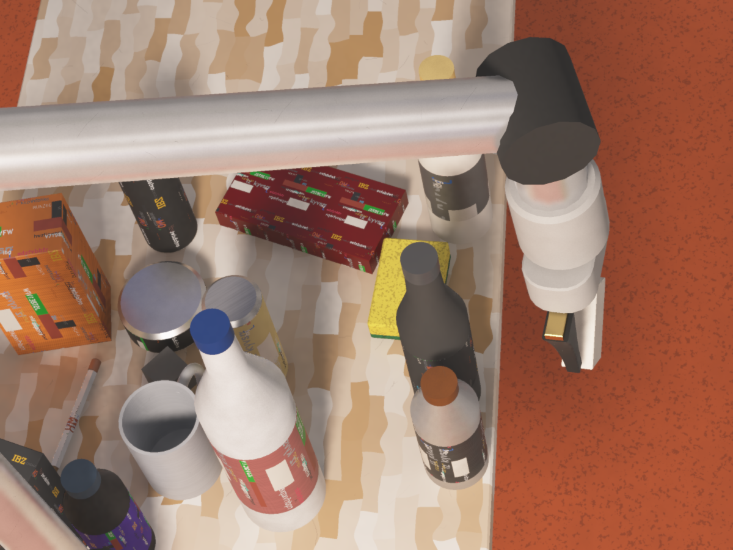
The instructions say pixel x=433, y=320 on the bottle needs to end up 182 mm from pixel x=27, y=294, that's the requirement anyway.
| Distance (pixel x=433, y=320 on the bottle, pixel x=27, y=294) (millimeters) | 387 |
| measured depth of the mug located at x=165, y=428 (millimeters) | 1540 |
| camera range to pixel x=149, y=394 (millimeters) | 1485 |
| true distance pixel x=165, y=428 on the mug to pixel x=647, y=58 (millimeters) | 1561 |
